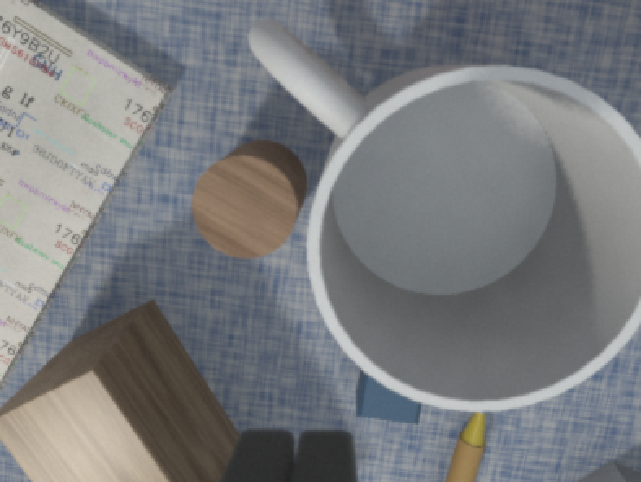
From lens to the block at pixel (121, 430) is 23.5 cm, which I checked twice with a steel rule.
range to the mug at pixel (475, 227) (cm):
27.1
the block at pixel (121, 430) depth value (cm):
23.5
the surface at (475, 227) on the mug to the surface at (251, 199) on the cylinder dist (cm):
10.4
